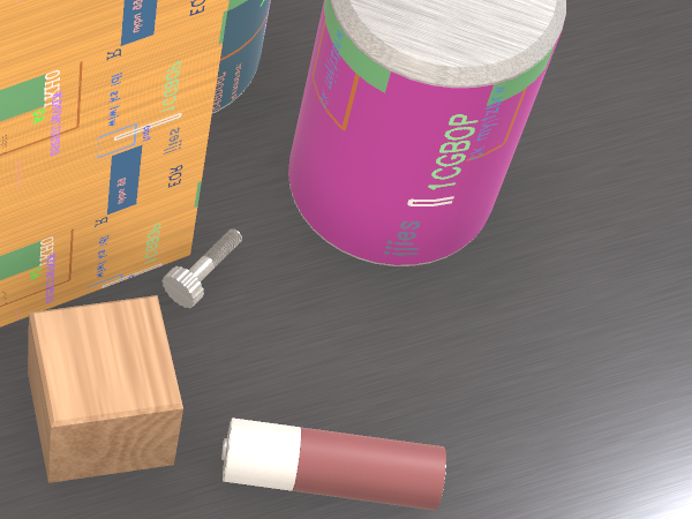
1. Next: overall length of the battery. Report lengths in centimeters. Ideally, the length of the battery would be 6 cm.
7.1 cm
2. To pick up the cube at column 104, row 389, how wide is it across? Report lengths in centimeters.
4.6 cm
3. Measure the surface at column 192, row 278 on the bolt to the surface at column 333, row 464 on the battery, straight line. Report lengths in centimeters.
8.5 cm
